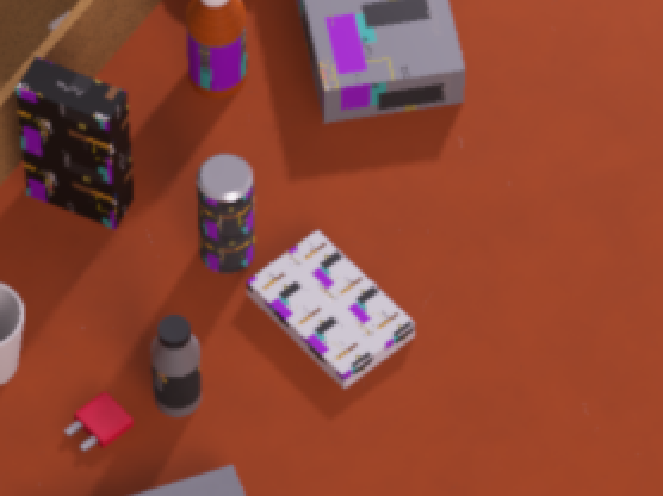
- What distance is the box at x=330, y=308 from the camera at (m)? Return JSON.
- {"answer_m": 3.71}
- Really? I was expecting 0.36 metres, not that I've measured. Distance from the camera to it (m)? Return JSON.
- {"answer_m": 3.71}
